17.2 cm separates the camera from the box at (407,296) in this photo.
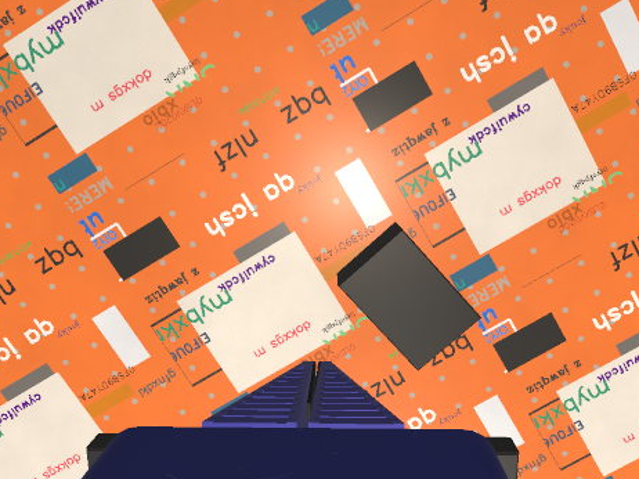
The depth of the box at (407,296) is 17.2 cm.
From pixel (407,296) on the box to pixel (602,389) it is 10.4 cm.
